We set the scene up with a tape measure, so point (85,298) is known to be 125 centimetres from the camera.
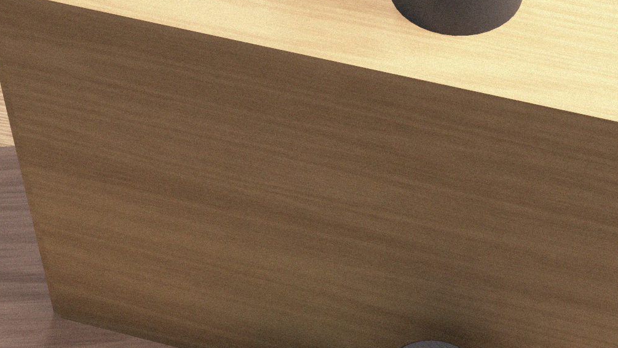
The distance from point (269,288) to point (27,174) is 20 centimetres.
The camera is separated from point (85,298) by 125 centimetres.
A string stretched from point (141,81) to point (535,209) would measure 28 centimetres.
